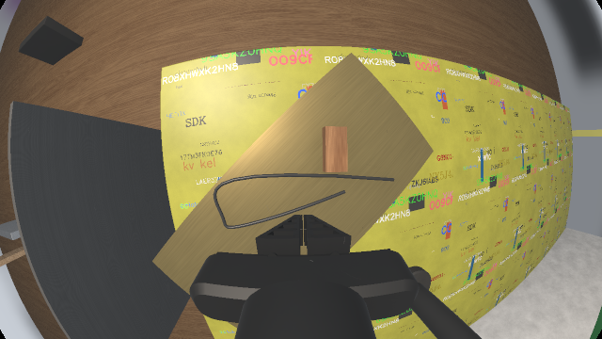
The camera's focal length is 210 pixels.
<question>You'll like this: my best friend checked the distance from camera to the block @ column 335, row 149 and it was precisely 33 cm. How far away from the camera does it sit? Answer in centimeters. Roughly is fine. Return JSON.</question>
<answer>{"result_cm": 33}</answer>
